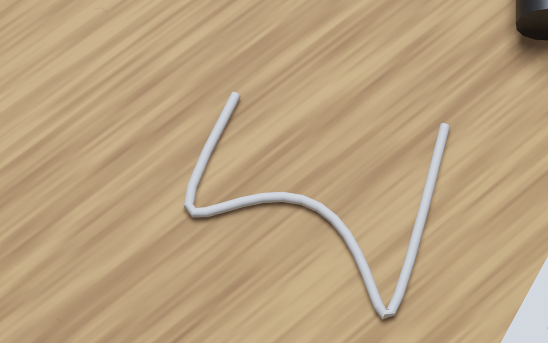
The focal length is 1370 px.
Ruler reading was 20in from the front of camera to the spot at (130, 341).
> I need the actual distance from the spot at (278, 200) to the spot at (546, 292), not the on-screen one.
Measured point to point, the spot at (278, 200) and the spot at (546, 292) are 4.2in apart.
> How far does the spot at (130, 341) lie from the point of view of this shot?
The distance between the lens and the spot at (130, 341) is 20in.
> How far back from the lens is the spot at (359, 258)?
The spot at (359, 258) has a depth from the camera of 20.4in.
